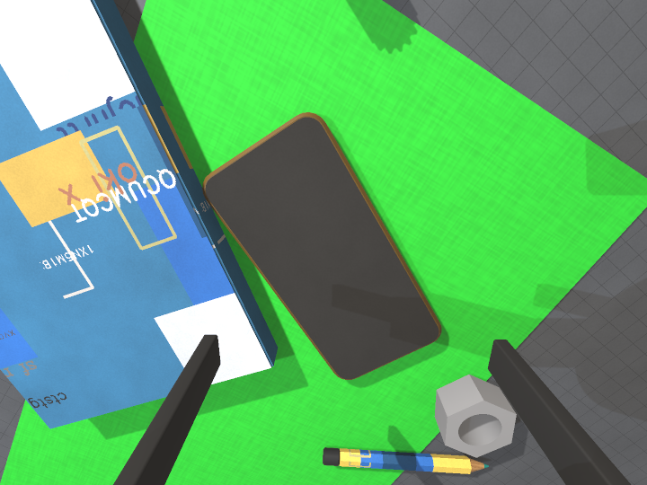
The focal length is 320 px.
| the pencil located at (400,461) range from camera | 21.4 centimetres |
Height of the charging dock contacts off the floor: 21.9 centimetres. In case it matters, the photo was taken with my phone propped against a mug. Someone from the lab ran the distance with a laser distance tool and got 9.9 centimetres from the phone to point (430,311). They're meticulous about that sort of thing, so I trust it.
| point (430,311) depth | 9.9 centimetres |
